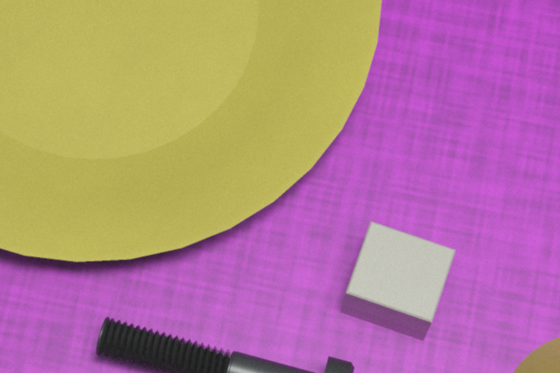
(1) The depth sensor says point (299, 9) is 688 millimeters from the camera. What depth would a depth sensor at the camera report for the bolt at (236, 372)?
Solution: 625 millimeters from the camera.
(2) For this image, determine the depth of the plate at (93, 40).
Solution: The camera is 686 millimeters from the plate at (93, 40).
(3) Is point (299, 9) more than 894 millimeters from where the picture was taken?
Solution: no
